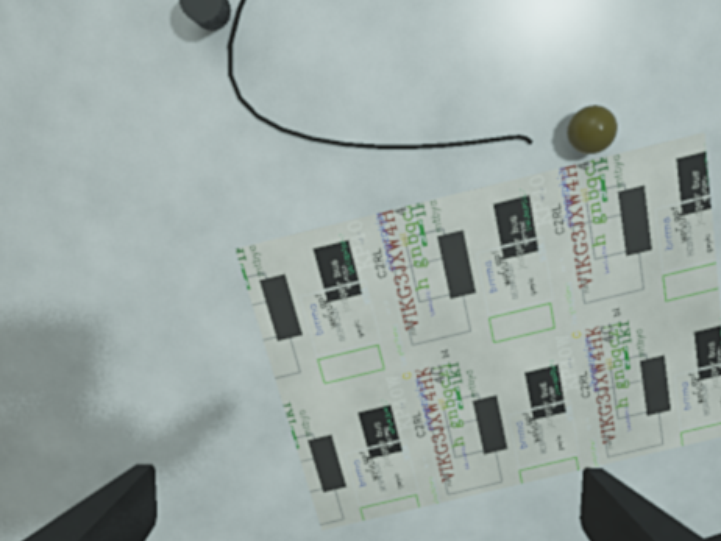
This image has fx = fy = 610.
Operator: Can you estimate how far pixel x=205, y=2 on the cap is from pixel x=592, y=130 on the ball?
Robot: around 22cm
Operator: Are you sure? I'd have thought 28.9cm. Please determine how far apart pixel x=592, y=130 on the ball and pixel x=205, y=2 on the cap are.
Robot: around 22cm
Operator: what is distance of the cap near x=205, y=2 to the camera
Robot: around 33cm
